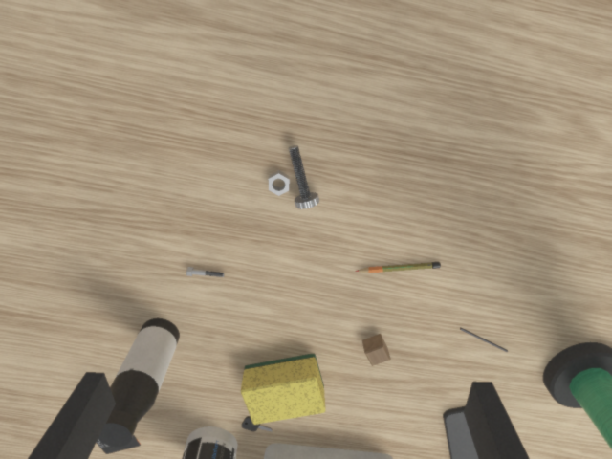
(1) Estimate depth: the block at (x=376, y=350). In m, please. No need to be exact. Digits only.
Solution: 0.47
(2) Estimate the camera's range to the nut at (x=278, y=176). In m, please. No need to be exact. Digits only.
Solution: 0.39
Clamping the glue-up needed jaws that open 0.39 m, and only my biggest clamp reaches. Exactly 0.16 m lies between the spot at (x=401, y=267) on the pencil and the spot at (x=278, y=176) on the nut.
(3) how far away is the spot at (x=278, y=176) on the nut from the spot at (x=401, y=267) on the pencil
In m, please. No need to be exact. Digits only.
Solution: 0.16
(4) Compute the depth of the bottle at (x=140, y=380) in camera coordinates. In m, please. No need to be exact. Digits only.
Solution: 0.39
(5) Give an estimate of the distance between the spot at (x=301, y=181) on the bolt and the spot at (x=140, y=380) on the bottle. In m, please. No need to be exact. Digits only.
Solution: 0.24
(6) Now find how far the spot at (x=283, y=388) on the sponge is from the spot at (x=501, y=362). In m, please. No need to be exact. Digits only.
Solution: 0.26
